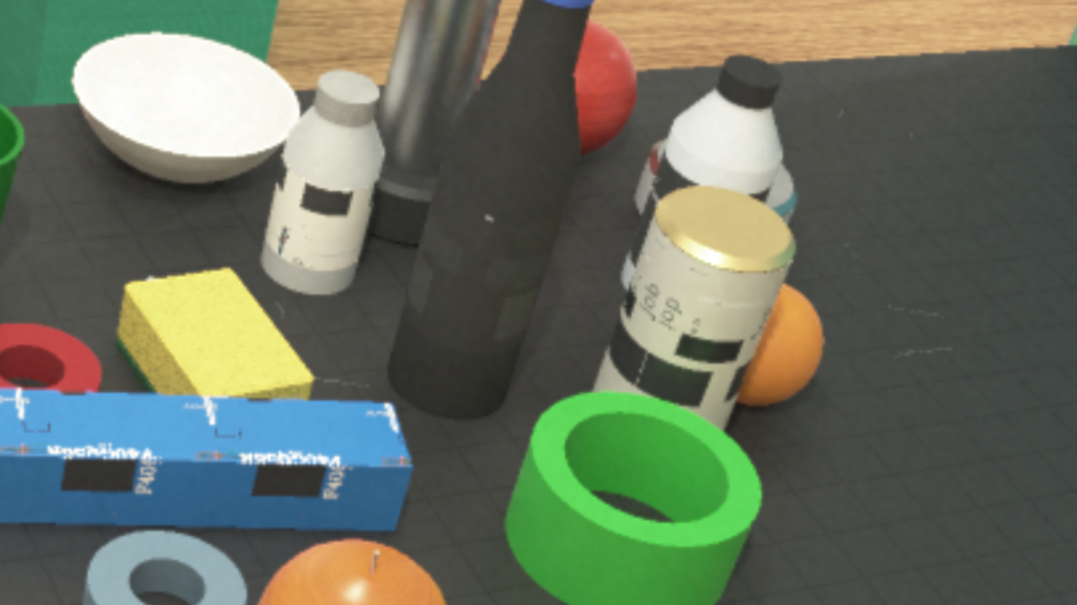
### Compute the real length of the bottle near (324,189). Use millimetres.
~113 millimeters.

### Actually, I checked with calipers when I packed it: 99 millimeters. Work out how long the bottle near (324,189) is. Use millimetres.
99 millimeters.

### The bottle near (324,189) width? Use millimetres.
~42 millimeters.

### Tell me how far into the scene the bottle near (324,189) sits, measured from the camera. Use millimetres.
~954 millimeters.

